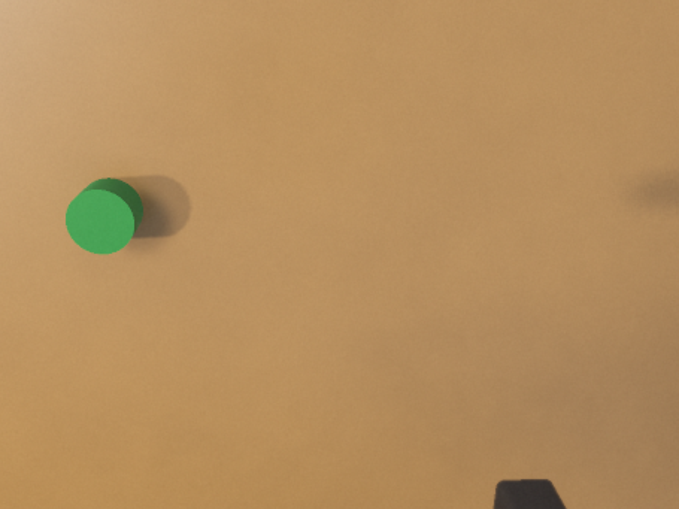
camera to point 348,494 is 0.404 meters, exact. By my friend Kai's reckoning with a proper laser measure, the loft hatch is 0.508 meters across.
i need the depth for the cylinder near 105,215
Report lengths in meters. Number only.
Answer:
0.302
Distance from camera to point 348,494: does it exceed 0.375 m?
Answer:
yes
